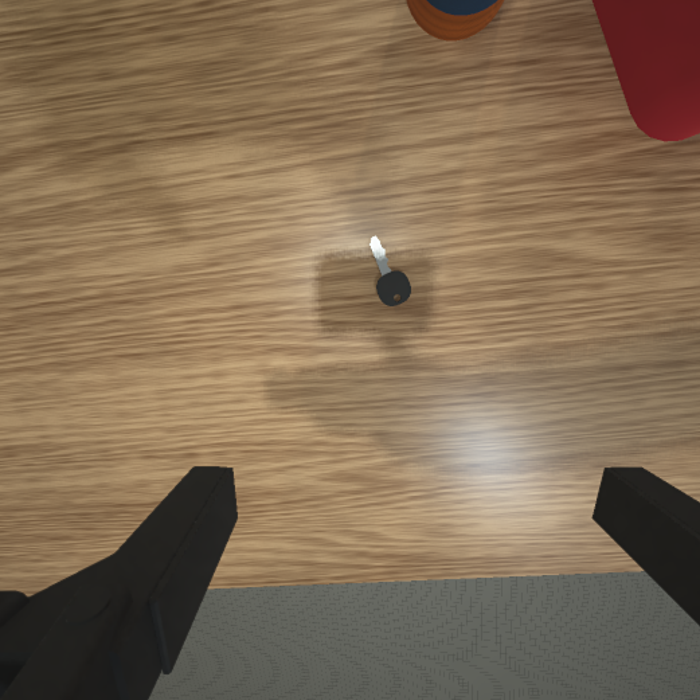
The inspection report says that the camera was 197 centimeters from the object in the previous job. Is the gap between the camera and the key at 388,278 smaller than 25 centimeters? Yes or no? Yes
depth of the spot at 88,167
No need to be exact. It's roughly 17 centimeters from the lens.
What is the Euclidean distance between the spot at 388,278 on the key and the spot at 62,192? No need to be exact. Around 18 centimeters.
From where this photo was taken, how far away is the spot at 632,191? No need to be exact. Depth: 17 centimeters.
